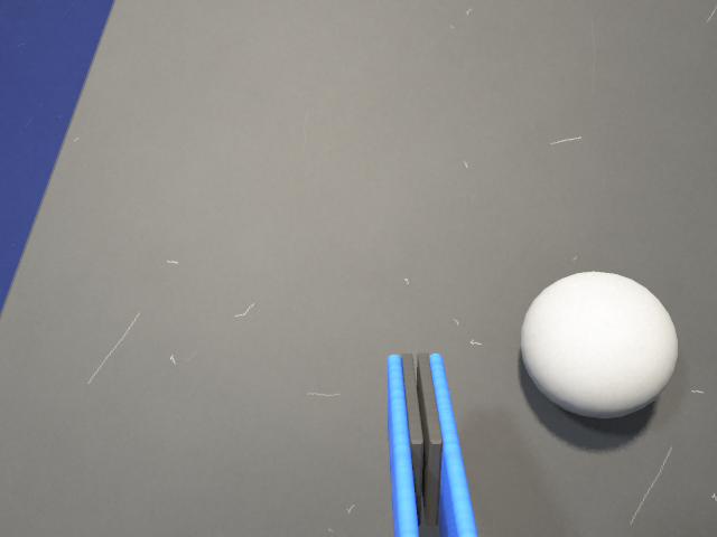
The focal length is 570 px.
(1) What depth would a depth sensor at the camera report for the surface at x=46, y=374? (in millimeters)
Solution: 176
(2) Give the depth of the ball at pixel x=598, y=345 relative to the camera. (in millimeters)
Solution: 139
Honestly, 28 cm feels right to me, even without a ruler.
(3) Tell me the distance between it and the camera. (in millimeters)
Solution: 139
